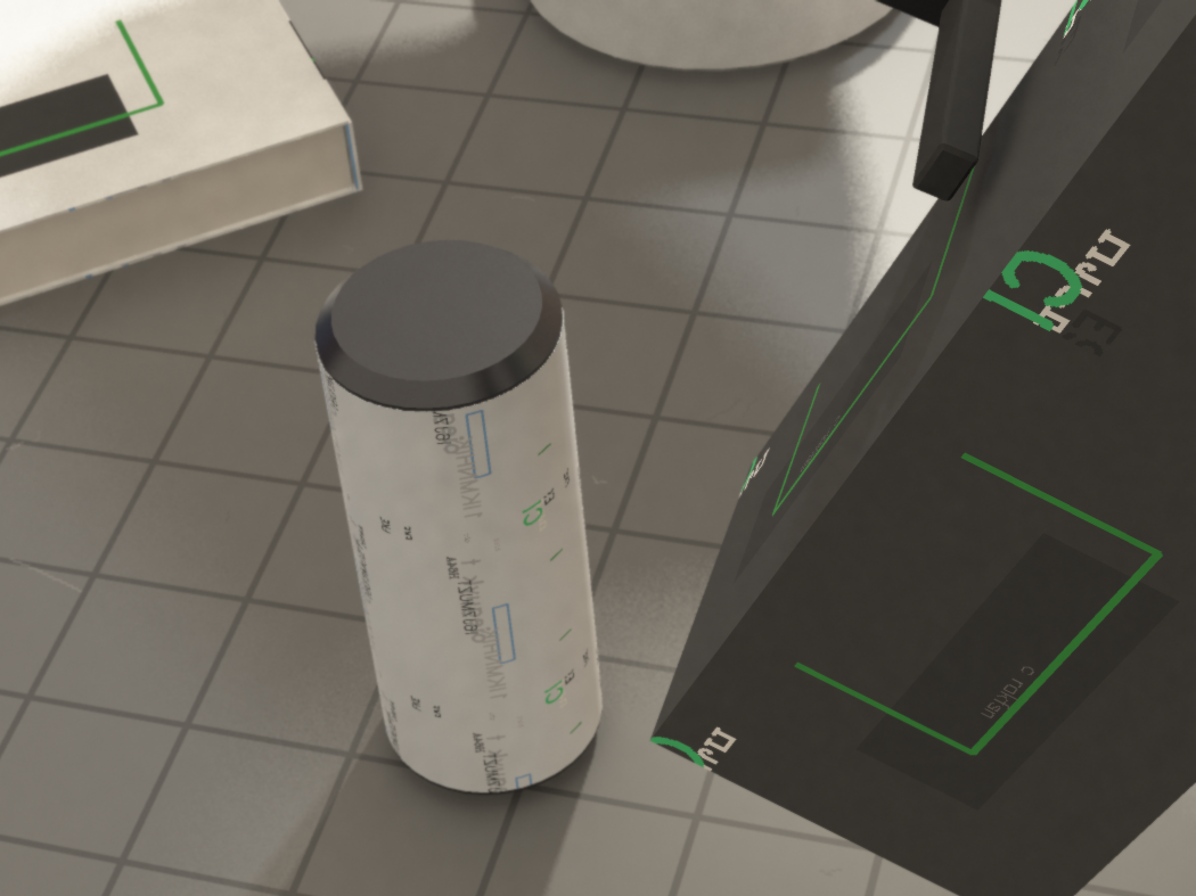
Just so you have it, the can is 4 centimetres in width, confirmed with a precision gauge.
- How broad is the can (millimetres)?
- No need to estimate: it's 40 mm.
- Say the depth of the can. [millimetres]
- Depth: 471 mm.
